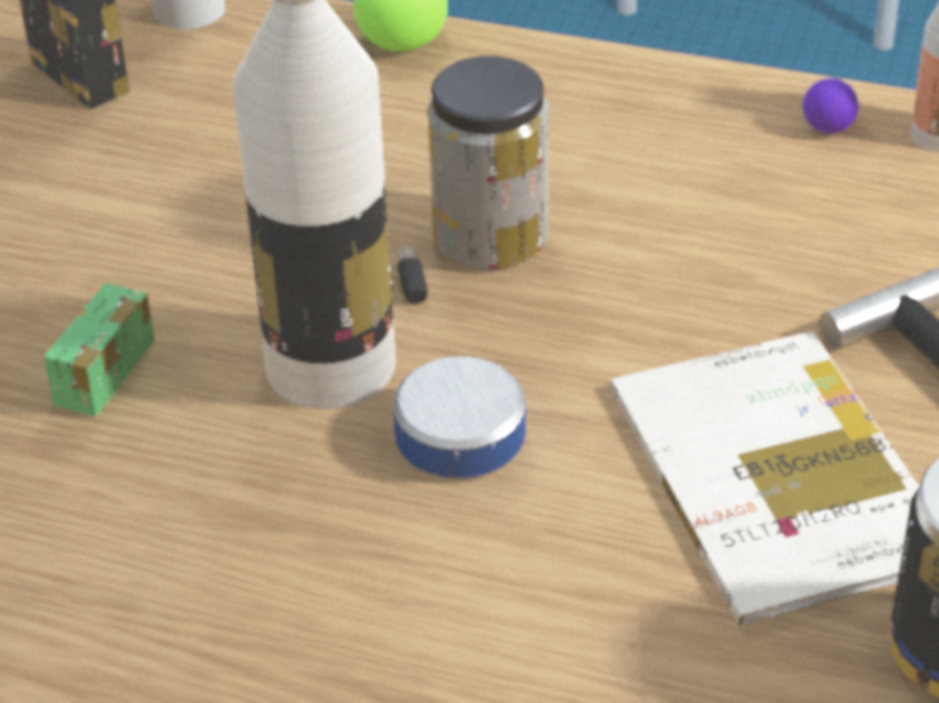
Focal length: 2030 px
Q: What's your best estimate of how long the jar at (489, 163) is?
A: I'd put the jar at (489, 163) at 0.15 metres.
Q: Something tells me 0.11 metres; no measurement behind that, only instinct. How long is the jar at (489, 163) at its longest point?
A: It measures roughly 0.15 metres.
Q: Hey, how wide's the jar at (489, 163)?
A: Close to 0.08 metres.
